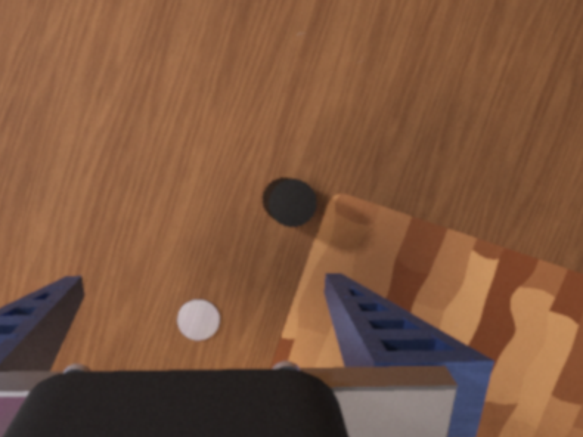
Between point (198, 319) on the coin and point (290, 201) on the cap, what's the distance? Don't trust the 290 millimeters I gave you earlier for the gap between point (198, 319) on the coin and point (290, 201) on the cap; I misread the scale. 85 millimeters.
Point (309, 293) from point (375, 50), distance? 137 millimeters.
